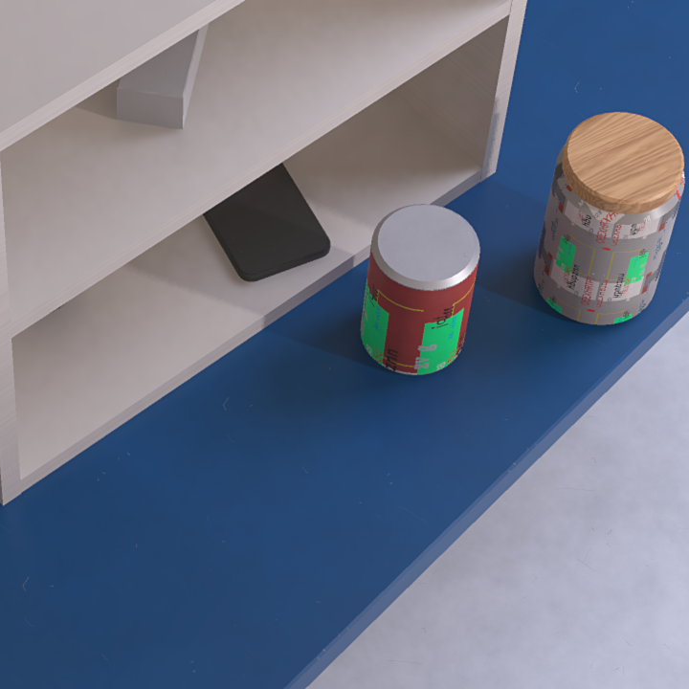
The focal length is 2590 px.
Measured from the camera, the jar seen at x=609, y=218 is 1.76 metres away.
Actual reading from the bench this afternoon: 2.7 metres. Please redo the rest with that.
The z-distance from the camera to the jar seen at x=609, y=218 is 2.7 metres.
